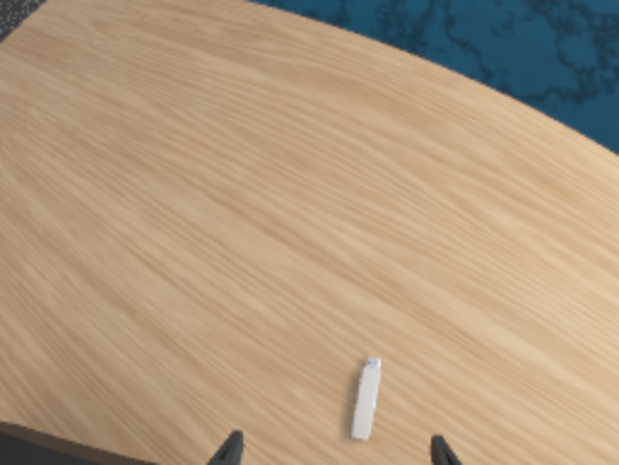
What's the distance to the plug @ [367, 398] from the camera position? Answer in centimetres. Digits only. 25.3
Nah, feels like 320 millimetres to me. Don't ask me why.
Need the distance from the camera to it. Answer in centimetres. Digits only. 25.3
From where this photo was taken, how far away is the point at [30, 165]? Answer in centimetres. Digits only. 39.6
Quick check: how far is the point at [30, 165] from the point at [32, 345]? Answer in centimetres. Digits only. 18.3
